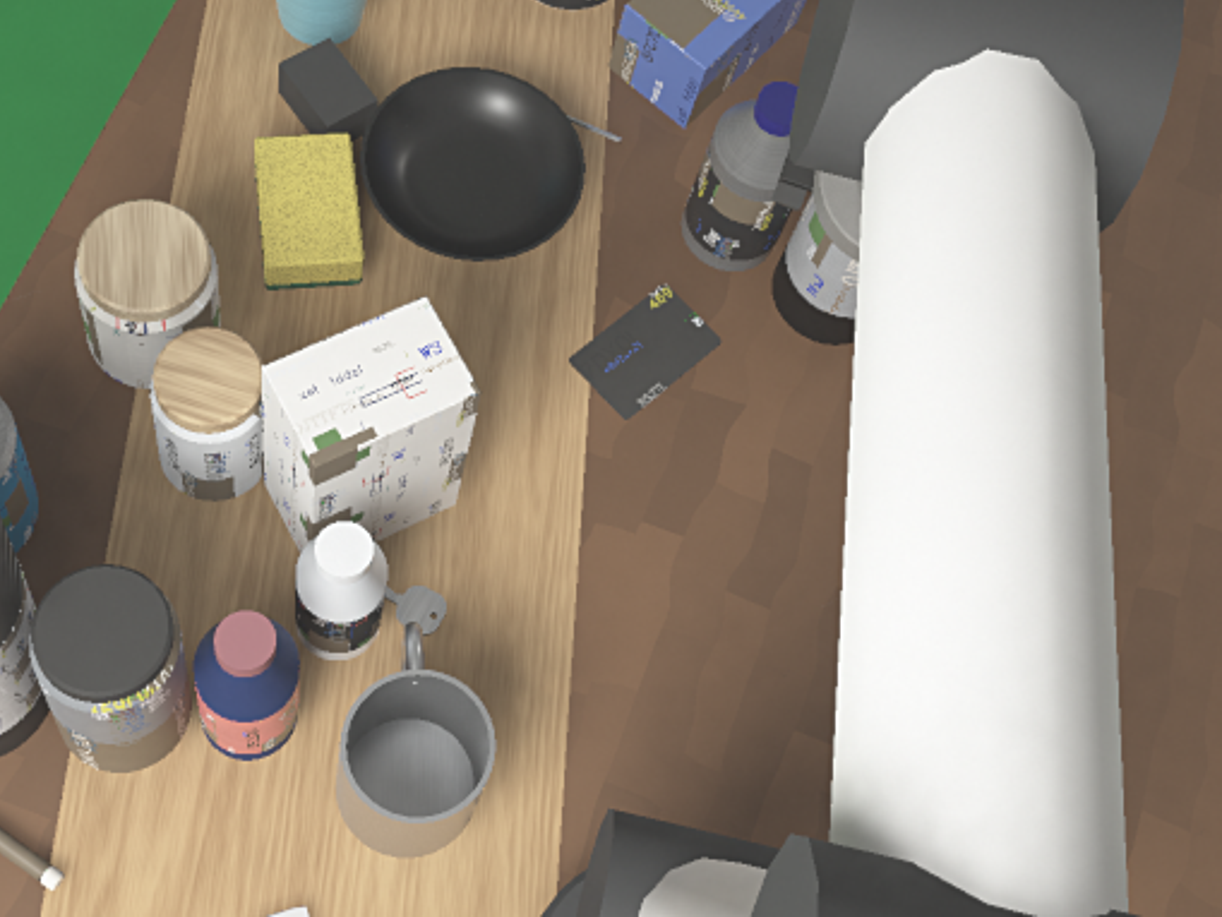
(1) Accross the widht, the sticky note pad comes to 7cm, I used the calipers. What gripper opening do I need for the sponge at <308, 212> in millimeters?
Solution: 58
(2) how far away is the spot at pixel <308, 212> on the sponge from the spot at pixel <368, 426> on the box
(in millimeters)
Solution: 238
